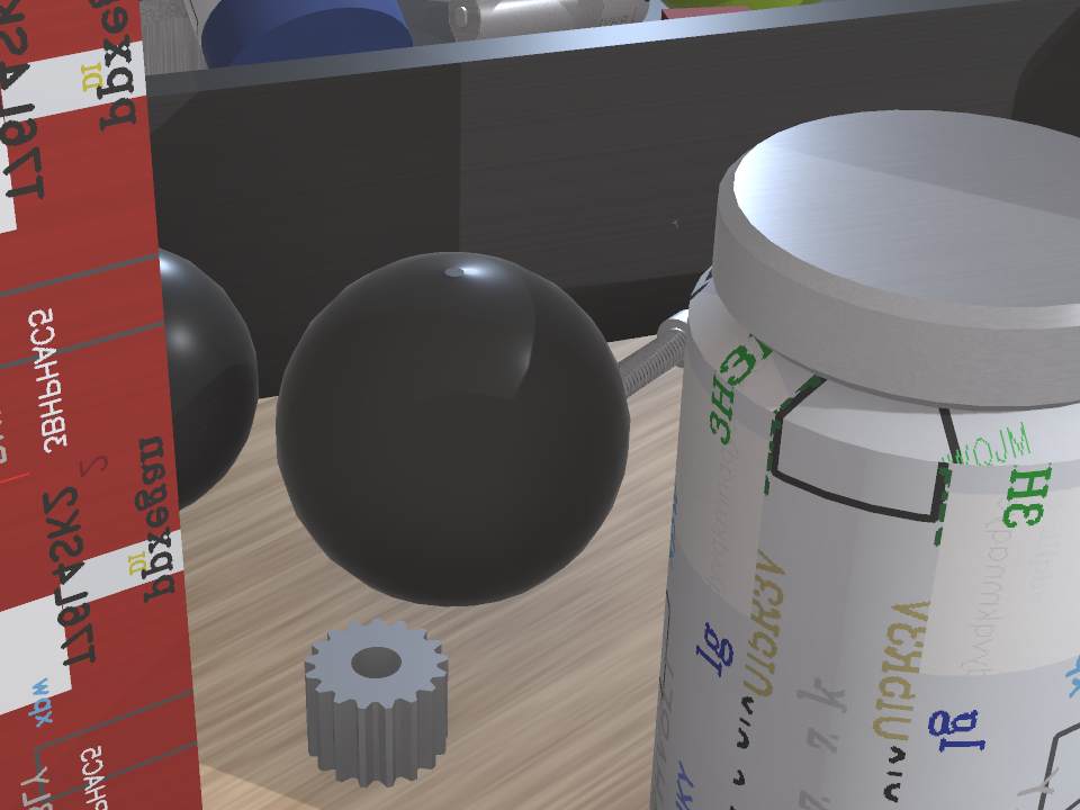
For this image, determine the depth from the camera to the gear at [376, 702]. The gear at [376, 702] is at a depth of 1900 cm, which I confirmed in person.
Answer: I think there's been a mix-up: it looks like 33.1 cm, not 1900 cm.
